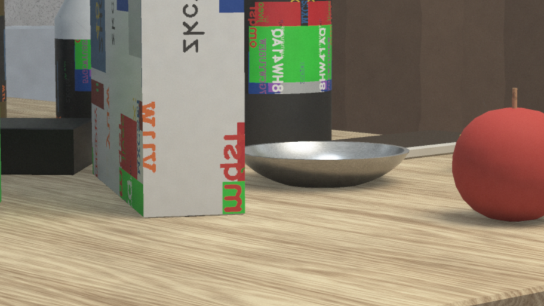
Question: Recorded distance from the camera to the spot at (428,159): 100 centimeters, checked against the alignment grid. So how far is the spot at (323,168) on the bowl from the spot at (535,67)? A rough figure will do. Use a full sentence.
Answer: A string stretched from the spot at (323,168) on the bowl to the spot at (535,67) would measure 151 centimeters.

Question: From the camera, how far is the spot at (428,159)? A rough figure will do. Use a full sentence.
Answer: The spot at (428,159) has a depth from the camera of 100 centimeters.

